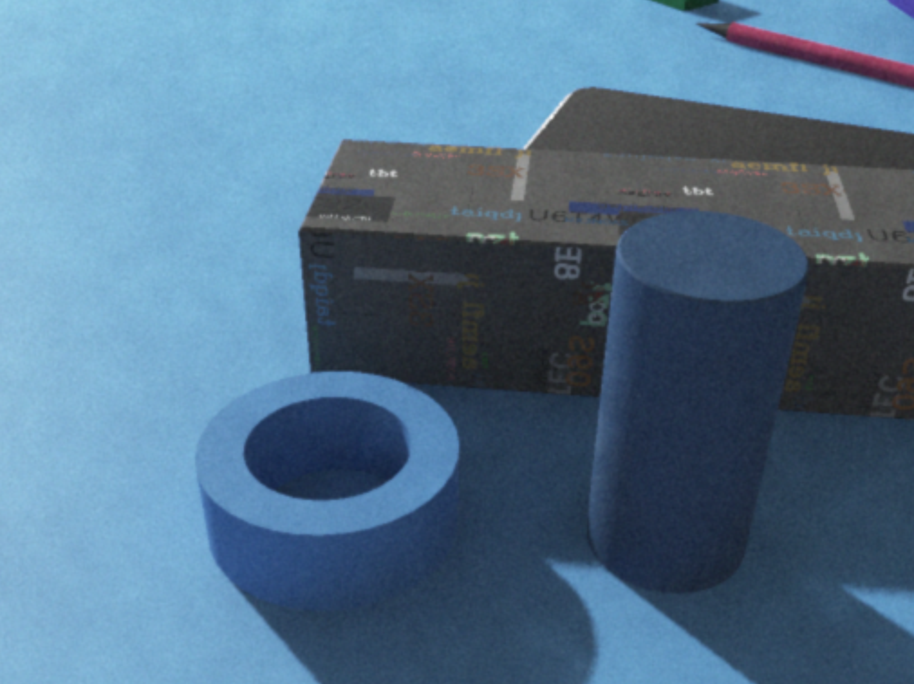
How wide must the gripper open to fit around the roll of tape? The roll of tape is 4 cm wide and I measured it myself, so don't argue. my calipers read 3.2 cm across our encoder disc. The width of the roll of tape is 4 cm.
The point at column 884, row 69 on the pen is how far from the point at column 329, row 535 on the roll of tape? The 3D distance between the point at column 329, row 535 on the roll of tape and the point at column 884, row 69 on the pen comes to 27.8 cm.
